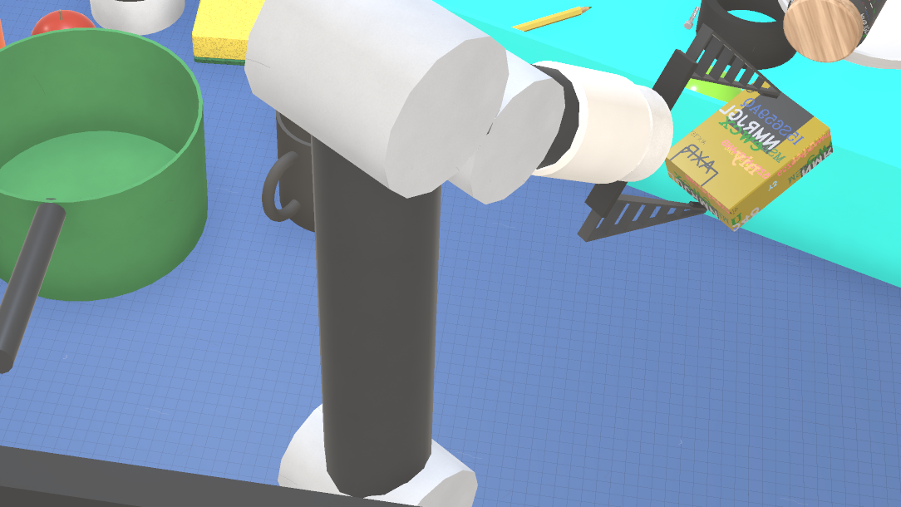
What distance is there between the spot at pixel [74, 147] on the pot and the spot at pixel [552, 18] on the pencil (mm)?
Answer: 455 mm.
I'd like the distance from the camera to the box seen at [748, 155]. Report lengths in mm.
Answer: 1138 mm.
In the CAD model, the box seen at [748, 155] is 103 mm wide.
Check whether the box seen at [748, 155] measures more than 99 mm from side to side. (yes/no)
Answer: Yes.
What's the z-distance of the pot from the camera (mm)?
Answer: 1507 mm.
